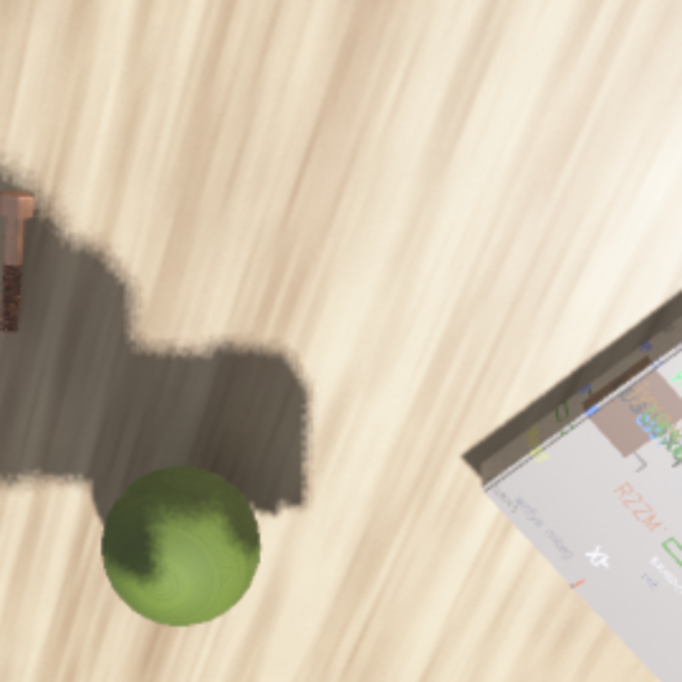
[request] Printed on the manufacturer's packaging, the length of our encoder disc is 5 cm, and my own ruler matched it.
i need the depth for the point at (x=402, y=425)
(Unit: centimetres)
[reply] about 25.6 cm
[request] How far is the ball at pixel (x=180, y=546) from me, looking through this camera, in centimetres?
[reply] about 23.1 cm
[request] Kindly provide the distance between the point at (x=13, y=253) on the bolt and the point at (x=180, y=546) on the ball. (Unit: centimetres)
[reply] about 8.3 cm
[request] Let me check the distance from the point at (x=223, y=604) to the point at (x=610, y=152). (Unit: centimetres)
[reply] about 13.2 cm
